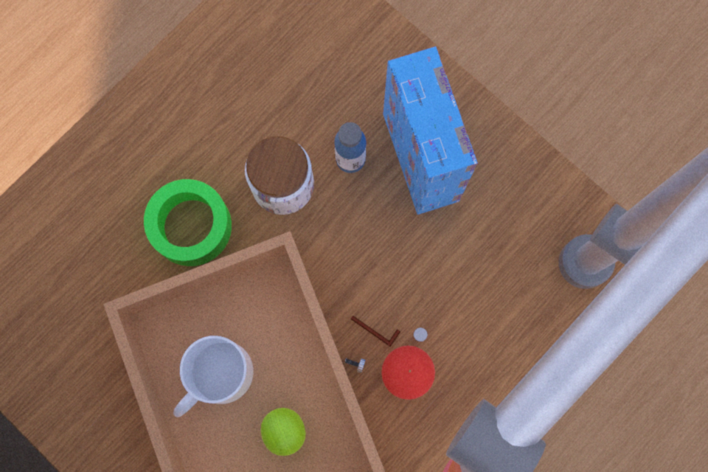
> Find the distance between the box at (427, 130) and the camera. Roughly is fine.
Approximately 112 cm
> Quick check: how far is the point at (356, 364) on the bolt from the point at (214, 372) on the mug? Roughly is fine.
Approximately 19 cm
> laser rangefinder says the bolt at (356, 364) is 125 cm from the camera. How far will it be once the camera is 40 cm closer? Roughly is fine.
85 cm
